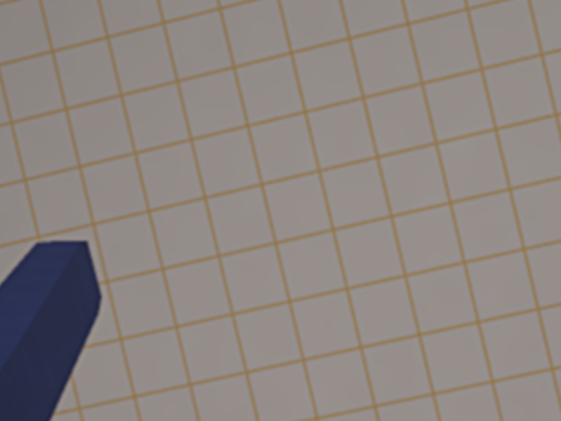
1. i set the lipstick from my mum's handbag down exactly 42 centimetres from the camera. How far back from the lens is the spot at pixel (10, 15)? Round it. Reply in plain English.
Close to 22 centimetres.
